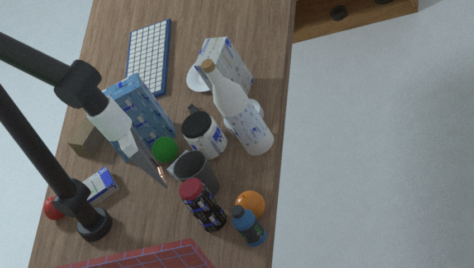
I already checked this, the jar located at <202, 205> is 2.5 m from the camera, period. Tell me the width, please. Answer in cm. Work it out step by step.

Distance from the camera = 250.0 cm (from the question)
Opposite edges: (191, 213), (213, 197)
Span in the image = √((213 - 191)² + (213 - 197)²) = 27 px
Focal length ≈ 1290 px
Real span = distance from the camera · span in the image / focal length = 250.0 · 27 / 1290 = 5.2 cm
